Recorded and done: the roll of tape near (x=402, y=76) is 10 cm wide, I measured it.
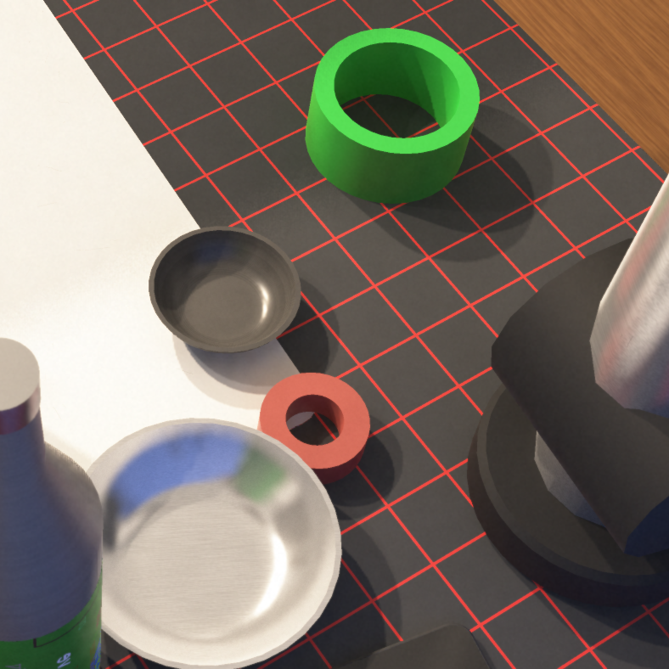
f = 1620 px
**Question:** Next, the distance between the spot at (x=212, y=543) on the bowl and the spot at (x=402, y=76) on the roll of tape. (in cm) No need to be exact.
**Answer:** Approximately 36 cm.

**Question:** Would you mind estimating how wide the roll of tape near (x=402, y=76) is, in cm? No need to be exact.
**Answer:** 10 cm.

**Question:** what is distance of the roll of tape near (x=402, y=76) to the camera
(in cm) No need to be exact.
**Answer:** Approximately 106 cm.

